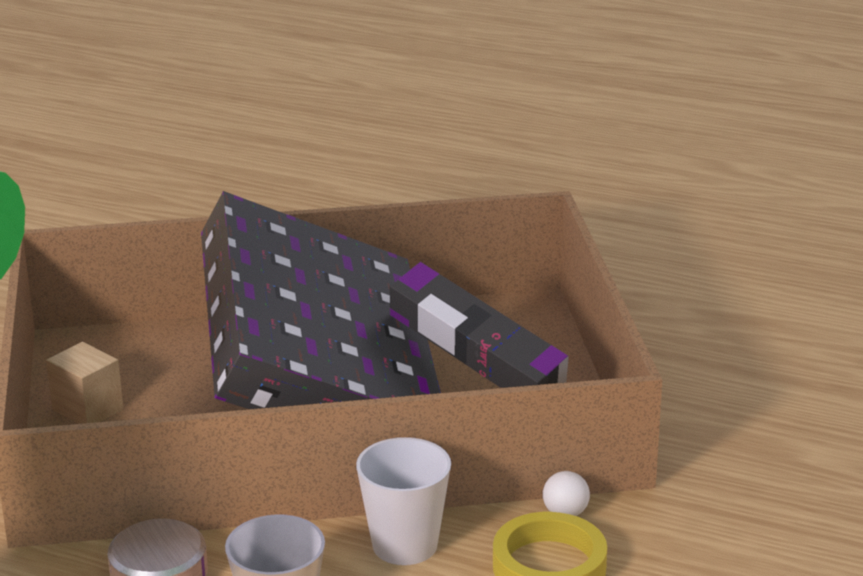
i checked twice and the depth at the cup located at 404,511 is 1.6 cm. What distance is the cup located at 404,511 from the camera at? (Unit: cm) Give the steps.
1.6 cm can't be right, so I'll go by the picture.
Actual size ≈ 7.2 cm
Edges: (362, 494), (442, 507)
Size in pixels = √((442 - 362)² + (507 - 494)²) = 81 px
Focal length ≈ 1850 px
Depth = focal length · actual size / size in pixels = 1850 · 7.2 / 81 = 164.4 cm
